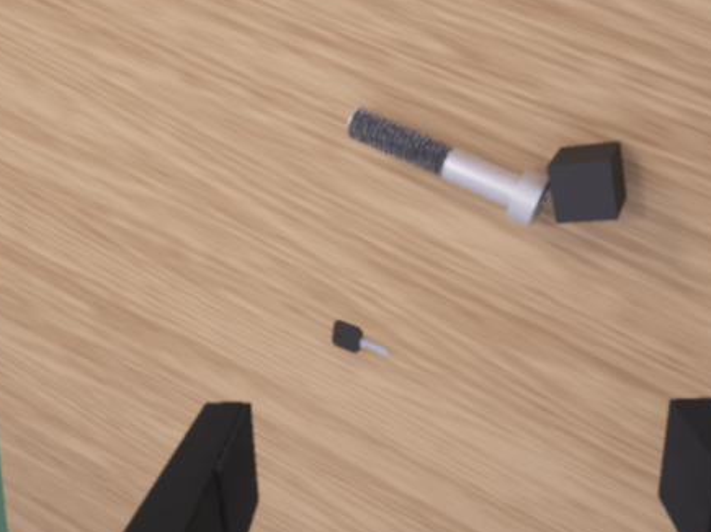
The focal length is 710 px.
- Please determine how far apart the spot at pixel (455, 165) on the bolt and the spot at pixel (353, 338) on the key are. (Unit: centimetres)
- It's about 17.4 centimetres.
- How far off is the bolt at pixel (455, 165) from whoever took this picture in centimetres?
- It's 39.2 centimetres away.
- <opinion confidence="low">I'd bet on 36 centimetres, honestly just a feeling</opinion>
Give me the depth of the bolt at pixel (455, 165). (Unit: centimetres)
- The camera is 39.2 centimetres from the bolt at pixel (455, 165).
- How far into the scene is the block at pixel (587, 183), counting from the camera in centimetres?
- Approximately 35.3 centimetres.
